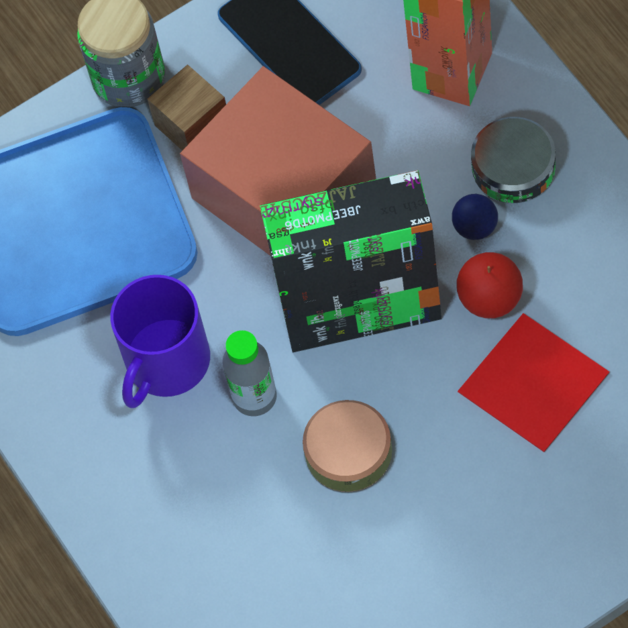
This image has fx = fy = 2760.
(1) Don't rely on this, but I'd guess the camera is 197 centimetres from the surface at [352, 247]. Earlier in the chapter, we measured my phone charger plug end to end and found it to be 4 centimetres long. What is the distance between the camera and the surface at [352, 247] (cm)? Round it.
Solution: 256
